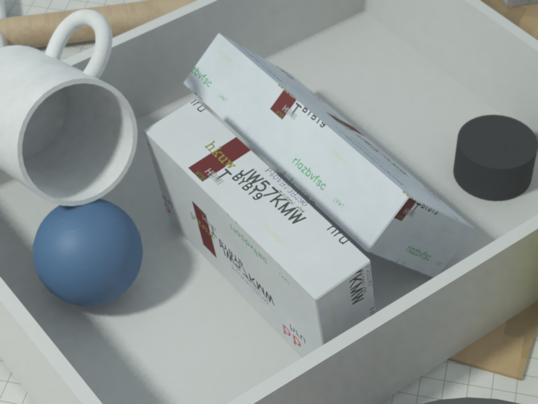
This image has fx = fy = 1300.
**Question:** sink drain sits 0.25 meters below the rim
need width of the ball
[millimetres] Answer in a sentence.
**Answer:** In reality, the ball is 65 millimetres wide.

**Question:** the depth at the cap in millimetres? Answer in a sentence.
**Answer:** Relative to the camera, the cap sits at a depth of 857 millimetres.

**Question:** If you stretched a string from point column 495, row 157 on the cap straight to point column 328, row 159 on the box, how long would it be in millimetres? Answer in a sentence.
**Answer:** The 3D distance between point column 495, row 157 on the cap and point column 328, row 159 on the box comes to 137 millimetres.

